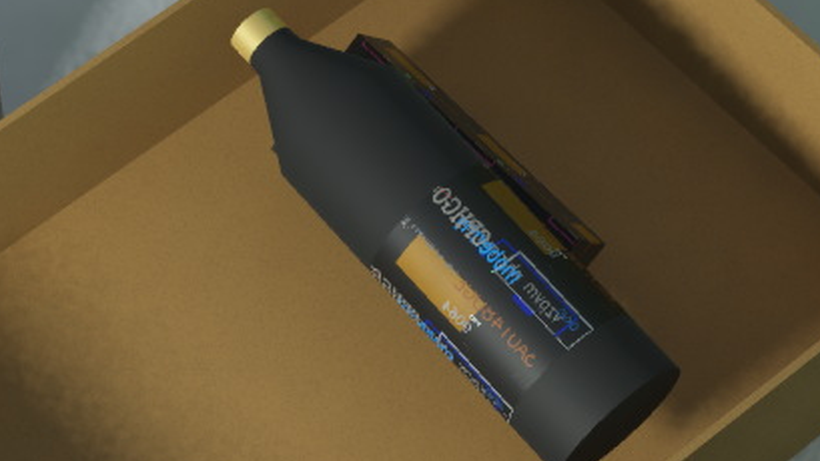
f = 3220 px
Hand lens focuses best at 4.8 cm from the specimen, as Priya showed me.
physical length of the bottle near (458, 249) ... 32 cm
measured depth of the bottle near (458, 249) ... 173 cm
